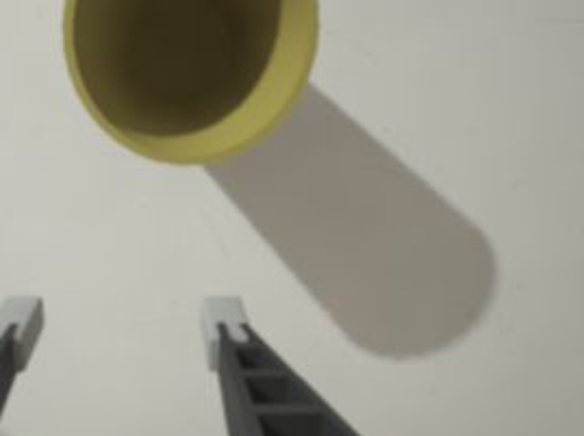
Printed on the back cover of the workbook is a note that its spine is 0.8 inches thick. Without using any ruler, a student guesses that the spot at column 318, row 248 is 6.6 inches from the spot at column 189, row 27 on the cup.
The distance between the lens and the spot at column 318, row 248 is 11.1 inches.
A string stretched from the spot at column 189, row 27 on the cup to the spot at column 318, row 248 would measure 4.9 inches.
